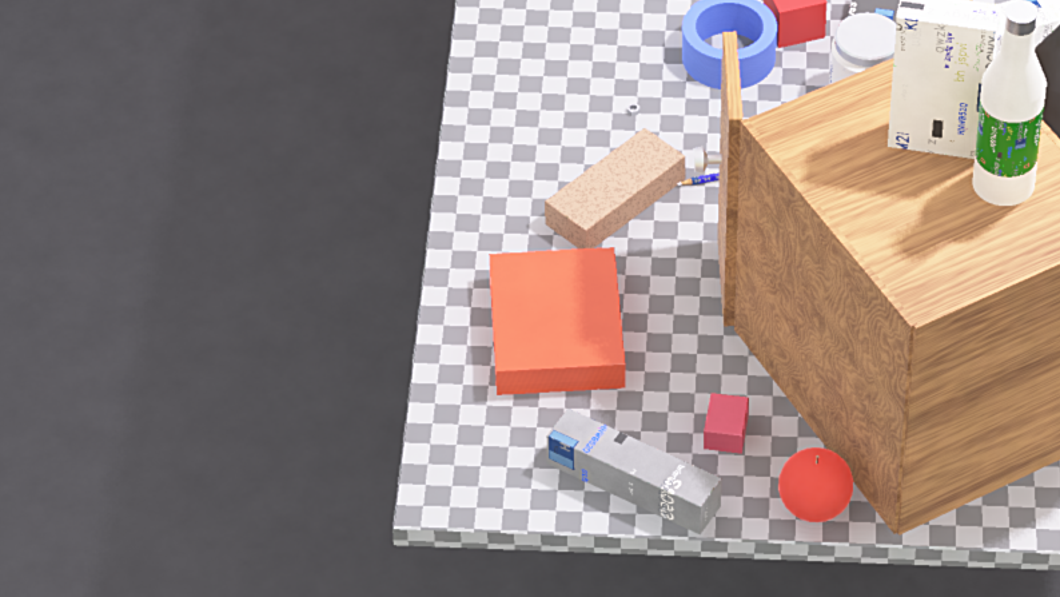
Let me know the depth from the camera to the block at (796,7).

13.5 feet

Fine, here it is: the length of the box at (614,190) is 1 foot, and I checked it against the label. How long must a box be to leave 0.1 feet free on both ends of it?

1.2 feet

